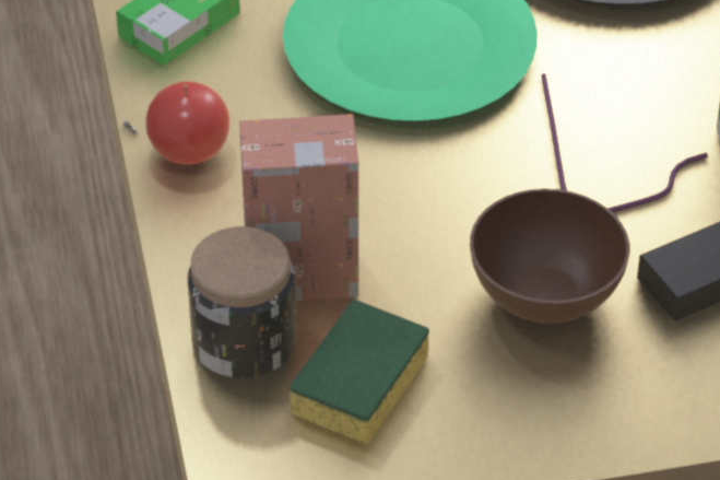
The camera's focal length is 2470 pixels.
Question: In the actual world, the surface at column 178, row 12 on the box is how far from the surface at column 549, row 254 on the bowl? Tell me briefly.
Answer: About 0.46 metres, straight-line.

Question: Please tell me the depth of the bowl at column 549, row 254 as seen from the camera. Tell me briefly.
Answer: Roughly 2.19 metres.

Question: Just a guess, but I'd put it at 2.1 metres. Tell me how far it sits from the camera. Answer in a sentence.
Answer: I'd estimate 2.19 metres.

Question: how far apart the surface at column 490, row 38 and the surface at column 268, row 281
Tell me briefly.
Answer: Around 0.47 metres.

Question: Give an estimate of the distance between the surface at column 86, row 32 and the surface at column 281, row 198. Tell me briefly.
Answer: About 1.6 metres apart.

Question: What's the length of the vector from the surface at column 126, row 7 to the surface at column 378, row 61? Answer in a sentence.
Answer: It's about 0.25 metres.

